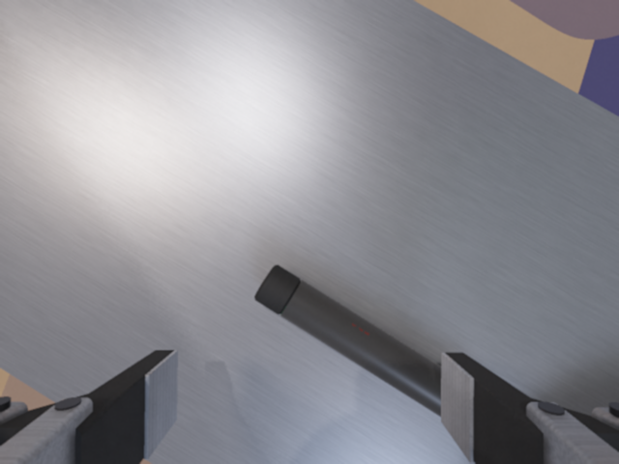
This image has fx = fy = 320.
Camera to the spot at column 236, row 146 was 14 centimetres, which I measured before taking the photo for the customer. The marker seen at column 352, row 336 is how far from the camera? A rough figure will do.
12 centimetres.
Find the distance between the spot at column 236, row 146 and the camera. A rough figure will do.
14 centimetres.
